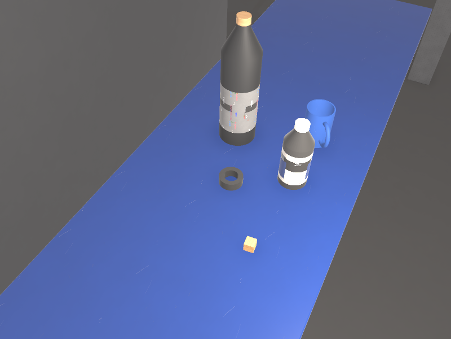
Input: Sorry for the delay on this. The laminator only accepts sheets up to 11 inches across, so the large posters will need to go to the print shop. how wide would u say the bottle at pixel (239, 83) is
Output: 3.3 inches
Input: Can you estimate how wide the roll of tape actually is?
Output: 2 inches
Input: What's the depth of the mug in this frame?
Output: 41.2 inches
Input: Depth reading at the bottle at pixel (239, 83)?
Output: 38.2 inches
